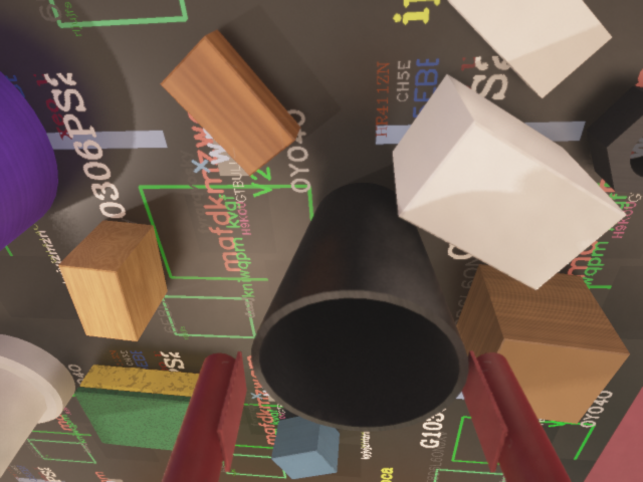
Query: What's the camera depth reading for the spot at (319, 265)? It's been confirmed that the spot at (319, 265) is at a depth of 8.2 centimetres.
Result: 8.2 centimetres
